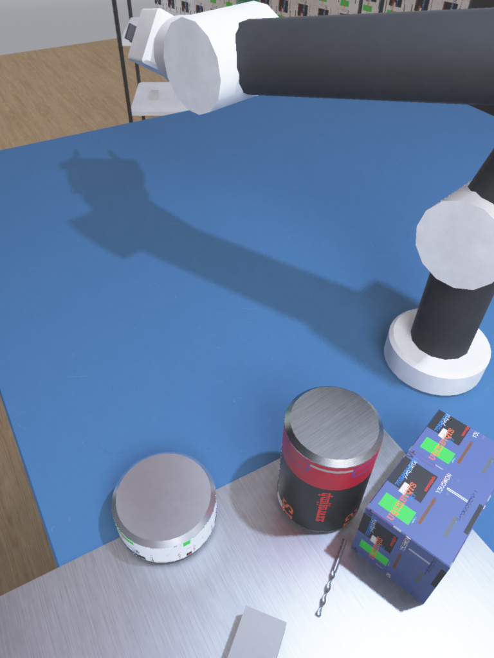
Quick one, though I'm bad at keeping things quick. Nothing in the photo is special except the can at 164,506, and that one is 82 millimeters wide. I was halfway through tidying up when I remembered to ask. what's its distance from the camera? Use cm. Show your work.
Real size ≈ 8.2 cm (as stated)
Endpoints: (115, 523), (215, 490)
Size in the image = √((215 - 115)² + (523 - 490)²) = 105 px
Focal length ≈ 520 px
Distance = focal length × real size / size in the image = 520 × 8.2 / 105 = 40.6 cm
